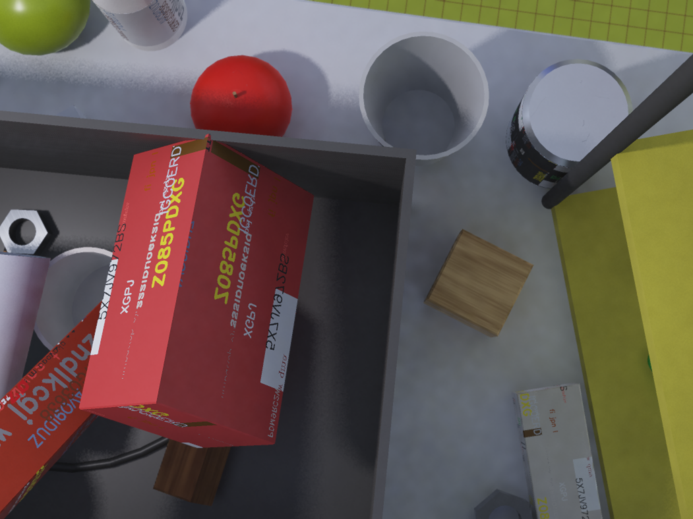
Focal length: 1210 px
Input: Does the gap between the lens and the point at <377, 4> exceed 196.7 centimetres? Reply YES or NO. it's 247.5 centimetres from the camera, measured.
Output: YES
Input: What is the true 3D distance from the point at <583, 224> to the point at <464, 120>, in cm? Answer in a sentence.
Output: The 3D distance between the point at <583, 224> and the point at <464, 120> comes to 16 centimetres.
